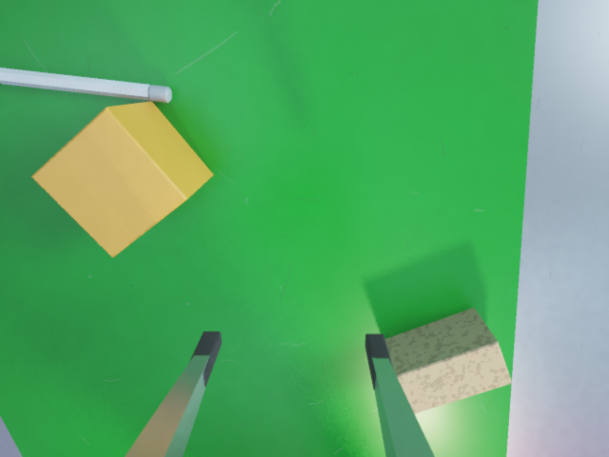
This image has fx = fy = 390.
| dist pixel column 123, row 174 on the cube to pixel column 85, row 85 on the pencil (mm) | 68 |
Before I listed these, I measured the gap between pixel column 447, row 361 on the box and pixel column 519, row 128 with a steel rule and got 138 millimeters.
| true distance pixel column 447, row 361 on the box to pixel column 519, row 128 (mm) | 138 |
